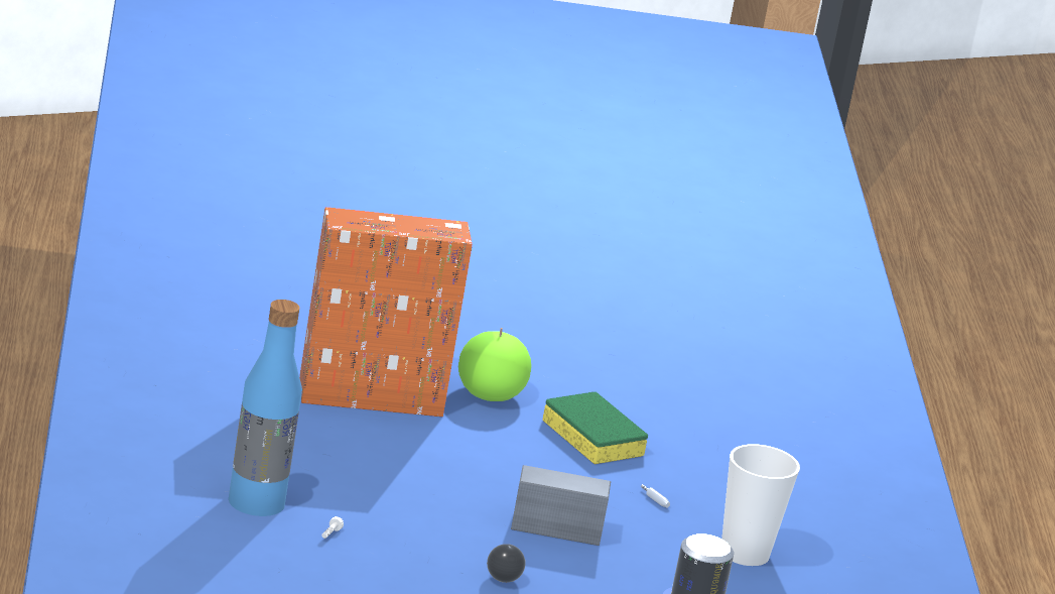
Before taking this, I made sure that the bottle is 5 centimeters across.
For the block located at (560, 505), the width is 8 centimeters.
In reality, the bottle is 5 centimeters wide.
